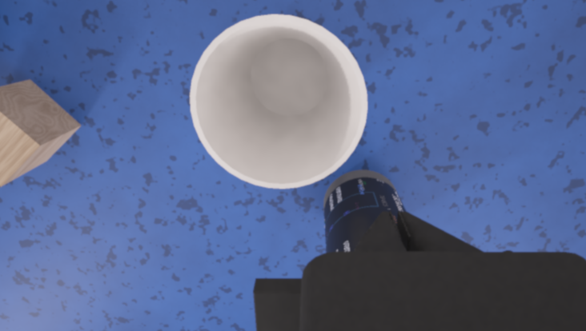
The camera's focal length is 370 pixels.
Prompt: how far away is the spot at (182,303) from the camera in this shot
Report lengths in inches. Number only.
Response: 14.7

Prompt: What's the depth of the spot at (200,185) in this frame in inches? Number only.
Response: 12.6

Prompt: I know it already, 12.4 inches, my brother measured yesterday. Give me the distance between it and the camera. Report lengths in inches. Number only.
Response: 12.4

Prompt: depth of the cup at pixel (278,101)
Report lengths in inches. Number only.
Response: 11

